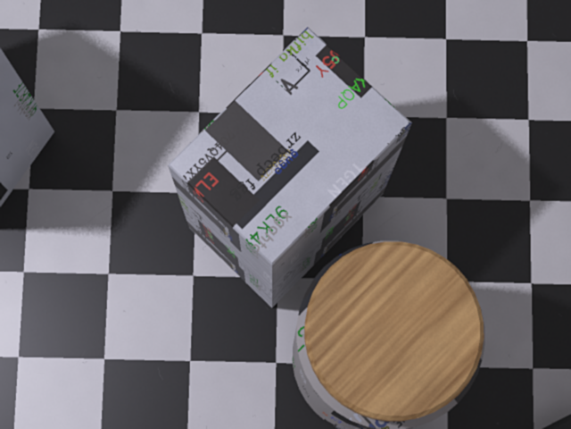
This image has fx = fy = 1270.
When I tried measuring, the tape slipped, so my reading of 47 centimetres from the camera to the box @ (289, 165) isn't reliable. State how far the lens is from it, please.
It's 57.7 centimetres away.
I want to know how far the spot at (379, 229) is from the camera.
73.2 centimetres from the camera.
